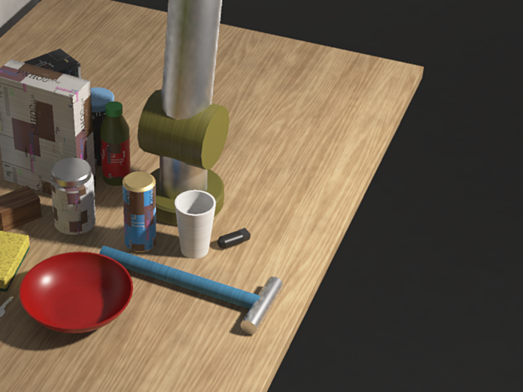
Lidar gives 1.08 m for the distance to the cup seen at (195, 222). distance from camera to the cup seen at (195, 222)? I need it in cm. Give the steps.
Distance from the camera = 108.0 cm (as stated)
There's nothing to calculate: the depth is 108.0 cm.
